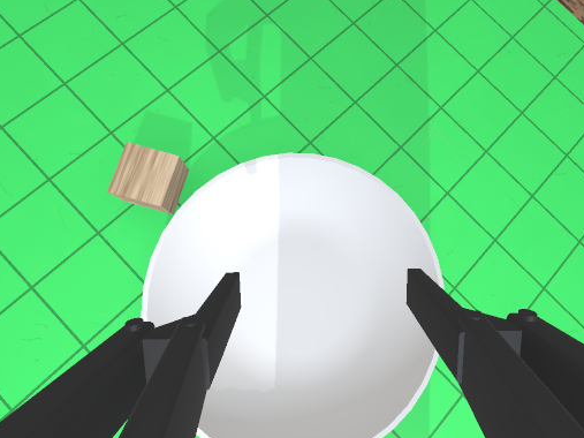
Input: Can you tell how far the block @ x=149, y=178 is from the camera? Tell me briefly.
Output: Measured from the camera, the block @ x=149, y=178 is 217 mm away.
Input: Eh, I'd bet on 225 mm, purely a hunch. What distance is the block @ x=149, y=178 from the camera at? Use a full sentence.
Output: Relative to the camera, the block @ x=149, y=178 sits at a depth of 217 mm.
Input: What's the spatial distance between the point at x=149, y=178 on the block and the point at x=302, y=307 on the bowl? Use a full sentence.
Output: The vector from the point at x=149, y=178 on the block to the point at x=302, y=307 on the bowl has a length of 124 mm.
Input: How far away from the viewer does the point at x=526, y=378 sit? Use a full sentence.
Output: The camera sees the point at x=526, y=378 at a depth of 71 mm.
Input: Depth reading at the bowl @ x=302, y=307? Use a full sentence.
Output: Relative to the camera, the bowl @ x=302, y=307 sits at a depth of 236 mm.
